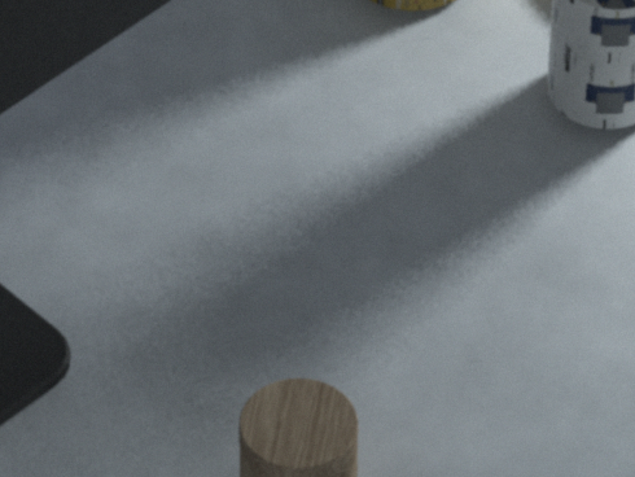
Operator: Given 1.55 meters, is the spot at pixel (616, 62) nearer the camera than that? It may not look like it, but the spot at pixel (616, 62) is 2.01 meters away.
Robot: No
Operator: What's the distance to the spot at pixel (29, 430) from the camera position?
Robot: 1.92 meters
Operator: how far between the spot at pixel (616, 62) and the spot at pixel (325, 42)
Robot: 0.16 meters
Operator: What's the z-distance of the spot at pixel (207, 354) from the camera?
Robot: 1.95 meters
